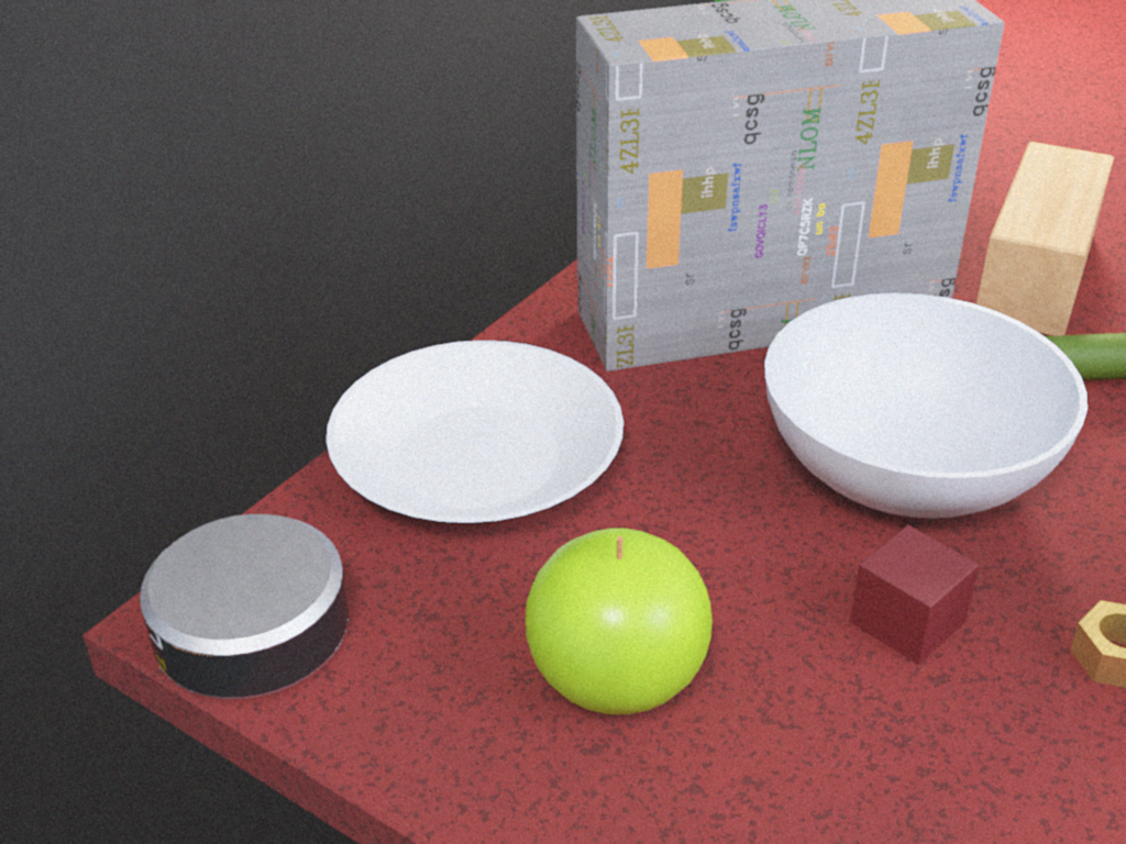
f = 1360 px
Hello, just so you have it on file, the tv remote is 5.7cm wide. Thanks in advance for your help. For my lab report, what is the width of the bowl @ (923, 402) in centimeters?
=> 14.7
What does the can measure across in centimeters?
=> 8.2
